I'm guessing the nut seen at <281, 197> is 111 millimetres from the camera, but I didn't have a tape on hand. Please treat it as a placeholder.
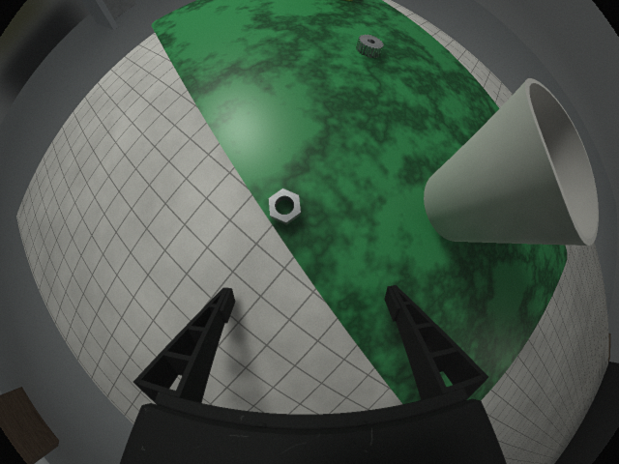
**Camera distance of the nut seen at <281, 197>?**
145 millimetres

